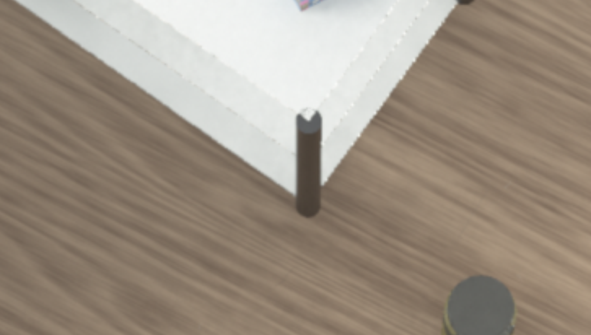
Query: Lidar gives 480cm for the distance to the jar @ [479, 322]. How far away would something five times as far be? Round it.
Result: 2400cm
